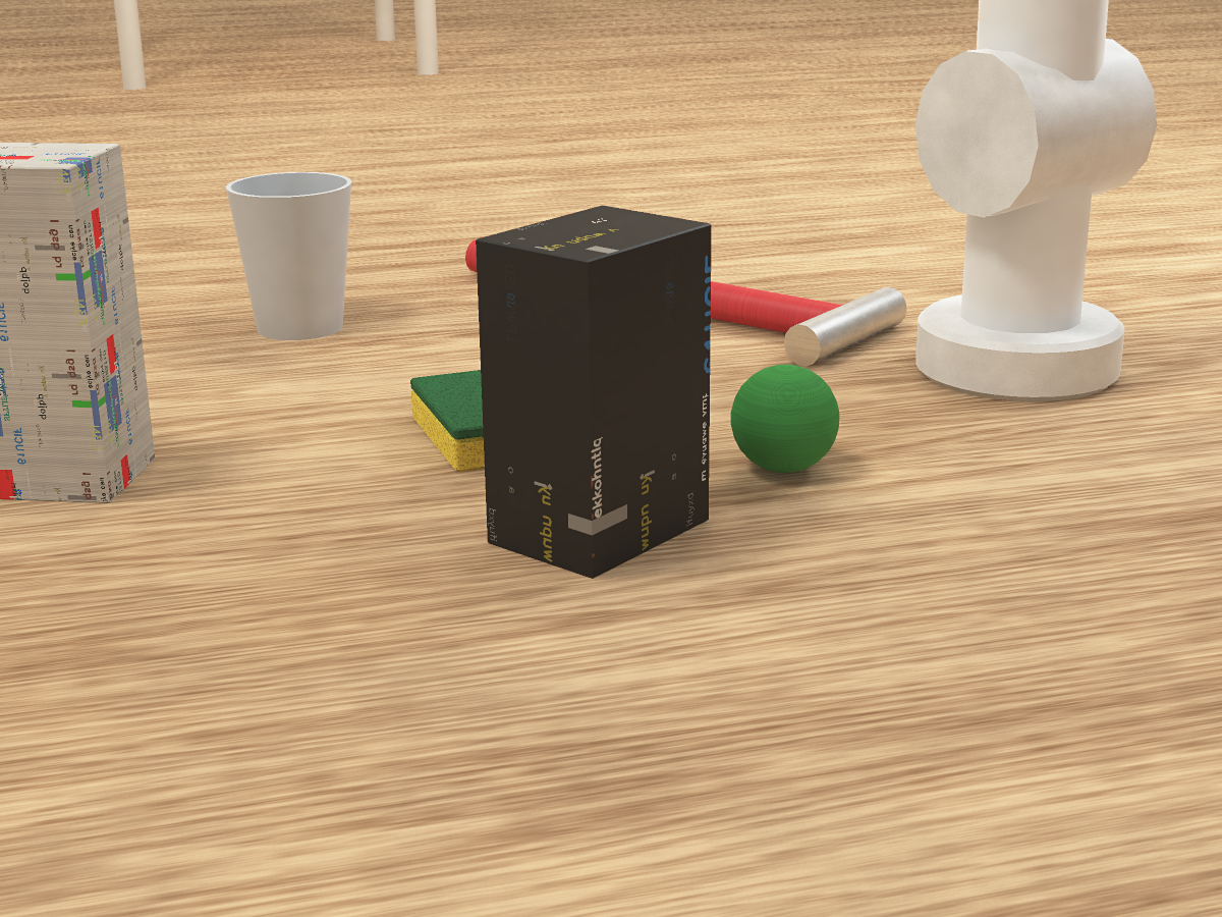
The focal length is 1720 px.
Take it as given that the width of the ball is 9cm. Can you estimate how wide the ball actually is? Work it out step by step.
Real size ≈ 9.0 cm (as stated)
No estimate is needed, so the answer is 9.0 cm.
